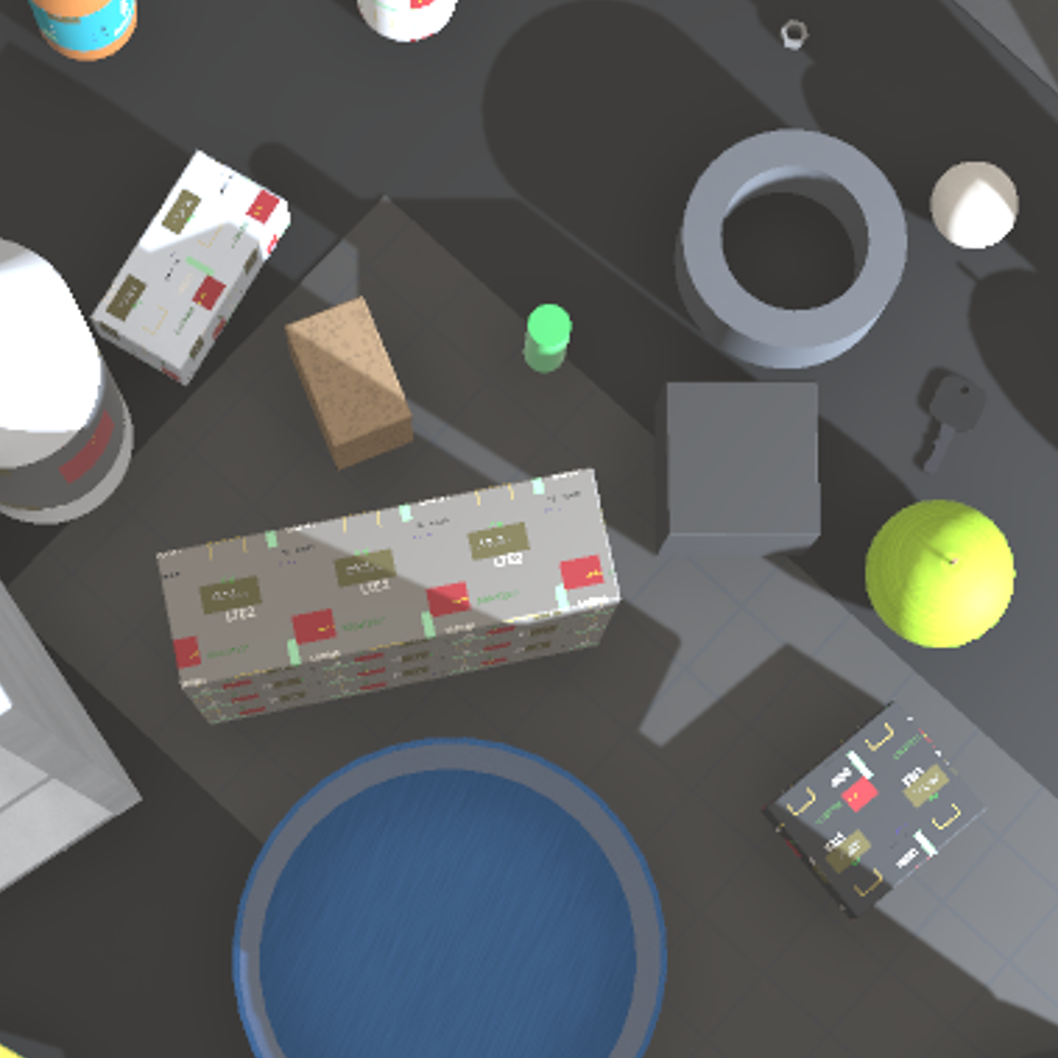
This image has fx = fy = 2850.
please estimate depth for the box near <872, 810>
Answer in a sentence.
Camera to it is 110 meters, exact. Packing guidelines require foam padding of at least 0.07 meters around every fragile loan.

110 meters can't be right. It looks like about 1.42 meters.

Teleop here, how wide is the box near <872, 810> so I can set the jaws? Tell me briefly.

0.09 meters, roughly.

